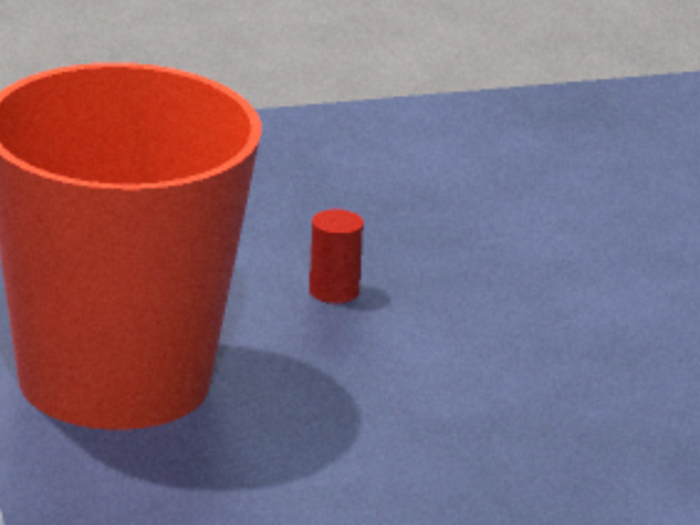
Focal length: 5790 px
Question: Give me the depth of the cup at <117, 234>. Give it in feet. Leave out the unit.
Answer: 5.5

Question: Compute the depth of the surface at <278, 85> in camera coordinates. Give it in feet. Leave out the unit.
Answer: 12.3

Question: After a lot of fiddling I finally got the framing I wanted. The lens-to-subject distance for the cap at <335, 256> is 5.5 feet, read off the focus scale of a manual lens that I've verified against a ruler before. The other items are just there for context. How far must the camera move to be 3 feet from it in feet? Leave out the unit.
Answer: 2.5

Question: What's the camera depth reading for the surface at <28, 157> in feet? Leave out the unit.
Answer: 5.3

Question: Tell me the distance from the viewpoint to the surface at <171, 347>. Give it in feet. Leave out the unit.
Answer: 5.3

